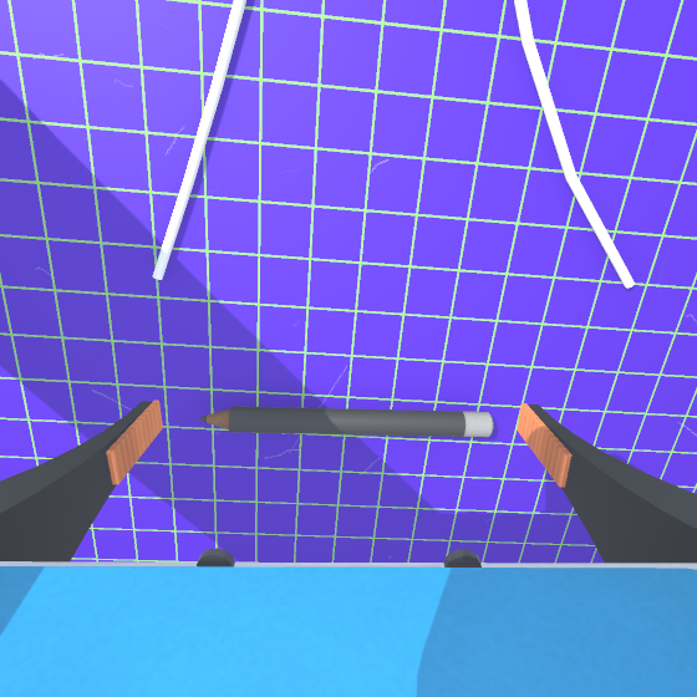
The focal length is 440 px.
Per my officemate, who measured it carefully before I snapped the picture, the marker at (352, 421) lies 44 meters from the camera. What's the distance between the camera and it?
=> That 44 meters doesn't fit this picture. I'd estimate 0.19 meters.
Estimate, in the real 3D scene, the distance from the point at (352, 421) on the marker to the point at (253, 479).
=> approximately 0.06 meters
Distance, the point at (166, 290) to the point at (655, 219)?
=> approximately 0.2 meters
